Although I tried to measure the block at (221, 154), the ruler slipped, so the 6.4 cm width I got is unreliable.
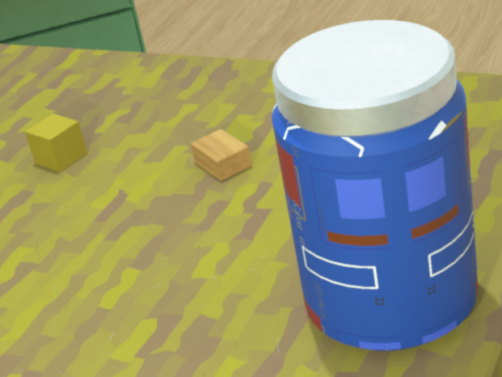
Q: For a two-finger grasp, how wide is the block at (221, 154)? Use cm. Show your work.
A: Distance from the camera ≈ 57.4 cm
Endpoints: (200, 165), (243, 143)
Apparent size = √((243 - 200)² + (165 - 143)²) = 48 px
Focal length ≈ 1070 px
Physical size = distance from the camera × apparent size / focal length = 57.4 × 48 / 1070 = 2.6 cm
